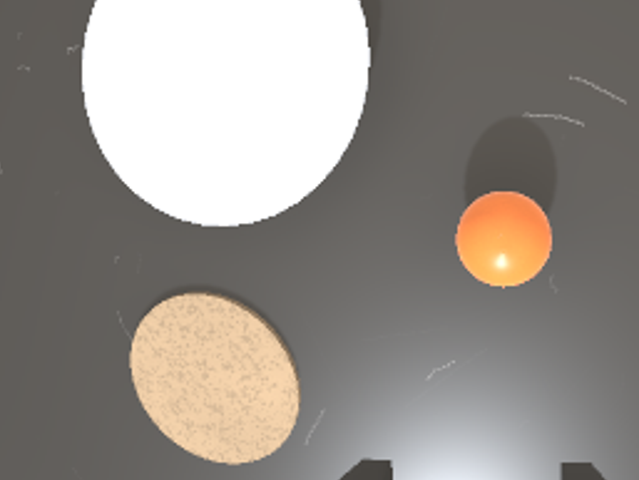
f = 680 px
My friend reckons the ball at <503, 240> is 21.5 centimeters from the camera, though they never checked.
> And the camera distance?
25.5 centimeters
